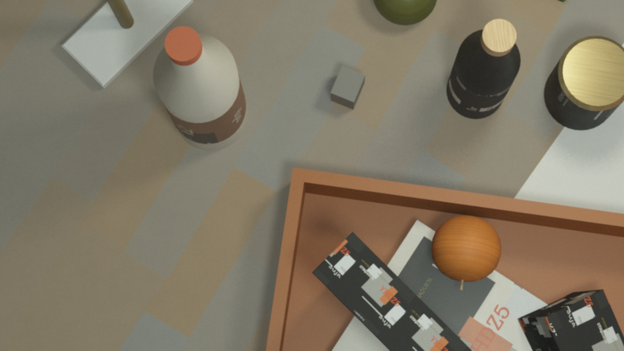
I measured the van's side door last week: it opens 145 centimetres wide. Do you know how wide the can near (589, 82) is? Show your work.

Depth ≈ 146.5 cm
Endpoints: (561, 57), (616, 108)
Size in the image = √((616 - 561)² + (108 - 57)²) = 75 px
Focal length ≈ 1530 px
Physical size = depth · size in the image / focal length = 146.5 · 75 / 1530 = 7.2 cm
